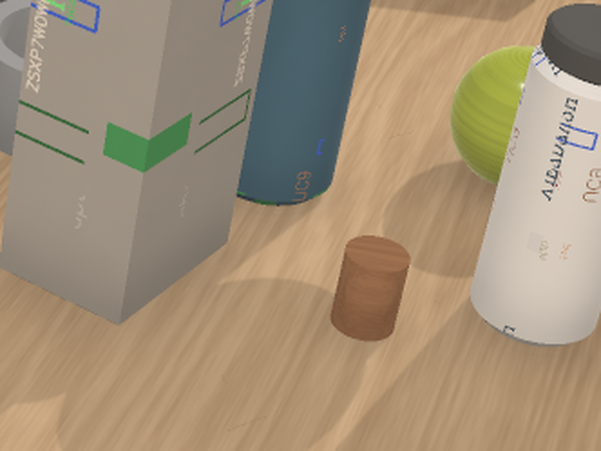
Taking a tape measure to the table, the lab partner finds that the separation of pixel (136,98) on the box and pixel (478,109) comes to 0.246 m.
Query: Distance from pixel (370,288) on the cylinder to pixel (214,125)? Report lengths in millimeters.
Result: 101 mm
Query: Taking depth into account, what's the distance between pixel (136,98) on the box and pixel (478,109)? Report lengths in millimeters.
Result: Using the given value, 246 mm.
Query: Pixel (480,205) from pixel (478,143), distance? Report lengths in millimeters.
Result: 34 mm
